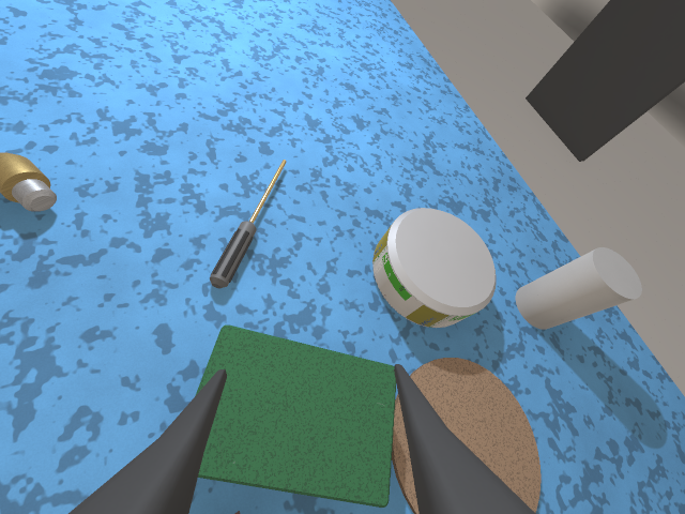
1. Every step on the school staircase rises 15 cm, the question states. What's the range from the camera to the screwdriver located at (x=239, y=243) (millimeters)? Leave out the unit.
197
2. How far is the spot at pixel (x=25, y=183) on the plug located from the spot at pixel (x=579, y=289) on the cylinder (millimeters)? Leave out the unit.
343
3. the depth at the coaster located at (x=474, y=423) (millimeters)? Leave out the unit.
194
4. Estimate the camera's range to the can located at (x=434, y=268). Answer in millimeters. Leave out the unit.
205
